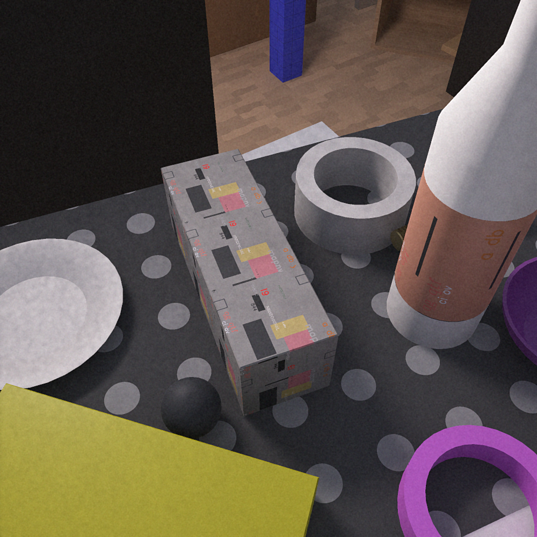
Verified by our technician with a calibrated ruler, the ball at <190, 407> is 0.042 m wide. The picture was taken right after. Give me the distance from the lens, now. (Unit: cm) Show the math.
Real span = 4.2 cm (from the question)
Edges: (162, 398), (220, 415)
Span in the image = √((220 - 162)² + (415 - 398)²) = 60 px
Focal length ≈ 570 px
Depth = focal length · real span / span in the image = 570 · 4.2 / 60 = 39.9 cm
